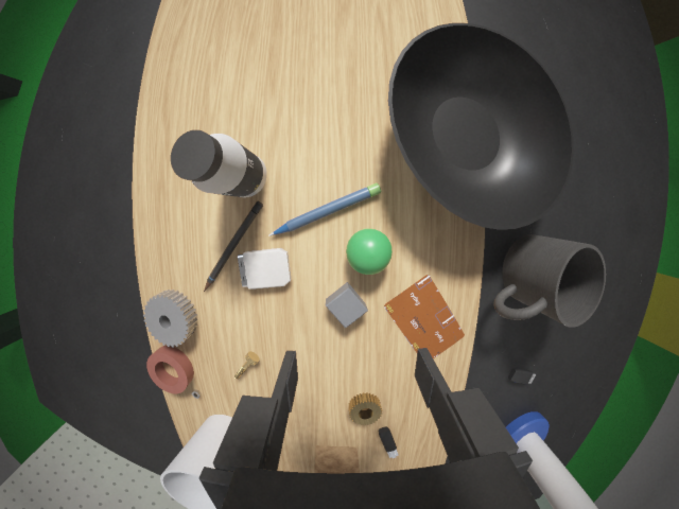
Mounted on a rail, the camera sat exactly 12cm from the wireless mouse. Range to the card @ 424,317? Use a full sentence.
The card @ 424,317 sits 27.7cm from the camera.
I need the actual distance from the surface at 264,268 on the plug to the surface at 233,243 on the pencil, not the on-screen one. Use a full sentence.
From the surface at 264,268 on the plug to the surface at 233,243 on the pencil it is 3.8cm.
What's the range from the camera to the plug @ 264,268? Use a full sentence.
In camera coordinates, the plug @ 264,268 has a depth of 25.4cm.
